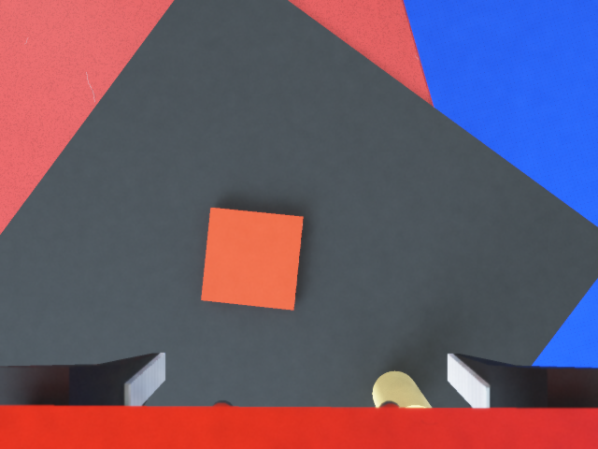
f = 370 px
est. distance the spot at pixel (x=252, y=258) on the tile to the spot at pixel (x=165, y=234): 2.8 in.
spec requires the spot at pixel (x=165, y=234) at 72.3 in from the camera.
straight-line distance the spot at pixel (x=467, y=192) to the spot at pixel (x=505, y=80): 38.5 in.
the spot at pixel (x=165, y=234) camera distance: 10.9 in.
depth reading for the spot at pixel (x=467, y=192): 10.7 in.
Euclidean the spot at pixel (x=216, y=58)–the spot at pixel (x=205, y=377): 9.5 in.
